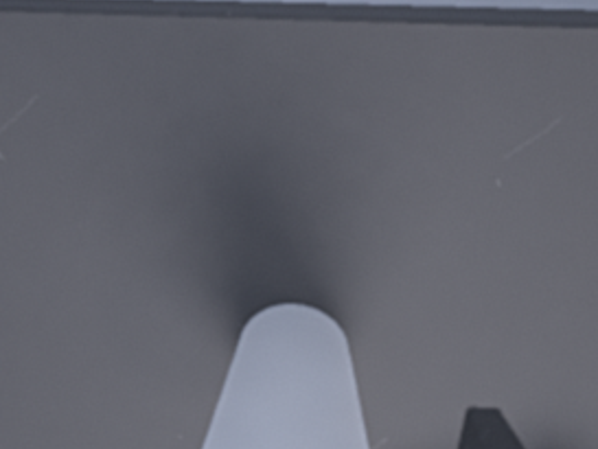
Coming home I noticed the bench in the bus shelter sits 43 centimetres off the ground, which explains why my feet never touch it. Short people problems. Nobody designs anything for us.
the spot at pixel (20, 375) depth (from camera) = 39 centimetres
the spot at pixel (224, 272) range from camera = 36 centimetres
